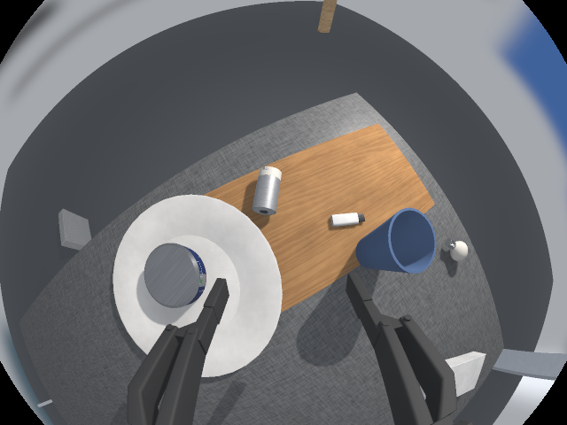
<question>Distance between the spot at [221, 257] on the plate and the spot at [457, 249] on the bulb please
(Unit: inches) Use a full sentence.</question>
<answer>Taking depth into account, the spot at [221, 257] on the plate and the spot at [457, 249] on the bulb are 15.7 in apart.</answer>
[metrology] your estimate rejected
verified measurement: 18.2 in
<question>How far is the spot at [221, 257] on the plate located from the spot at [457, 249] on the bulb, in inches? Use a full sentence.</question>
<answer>The spot at [221, 257] on the plate and the spot at [457, 249] on the bulb are 18.2 in apart.</answer>
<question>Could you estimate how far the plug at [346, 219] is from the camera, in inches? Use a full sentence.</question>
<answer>The distance from the camera to the plug at [346, 219] is 12.8 in.</answer>
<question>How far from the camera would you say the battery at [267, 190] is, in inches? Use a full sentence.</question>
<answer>The battery at [267, 190] has a depth from the camera of 11.9 in.</answer>
